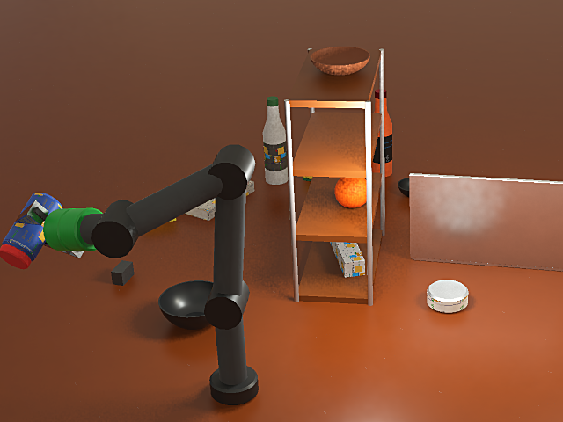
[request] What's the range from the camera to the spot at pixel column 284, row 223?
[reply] About 2.56 m.
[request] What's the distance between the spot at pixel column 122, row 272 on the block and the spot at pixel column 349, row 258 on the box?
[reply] About 0.5 m.
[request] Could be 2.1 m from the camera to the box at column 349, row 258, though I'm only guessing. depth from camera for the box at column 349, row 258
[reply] About 2.29 m.
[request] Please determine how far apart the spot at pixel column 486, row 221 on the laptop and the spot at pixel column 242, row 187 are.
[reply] About 0.75 m.
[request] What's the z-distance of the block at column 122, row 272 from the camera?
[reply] About 2.32 m.
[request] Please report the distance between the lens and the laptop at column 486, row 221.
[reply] About 2.27 m.
